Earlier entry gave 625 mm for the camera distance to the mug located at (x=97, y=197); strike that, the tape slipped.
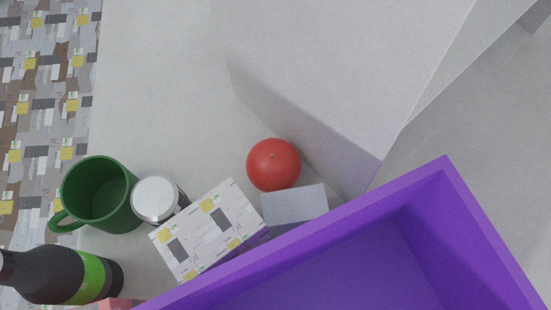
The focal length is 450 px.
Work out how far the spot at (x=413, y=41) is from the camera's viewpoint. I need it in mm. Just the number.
245
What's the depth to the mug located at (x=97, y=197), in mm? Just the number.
616
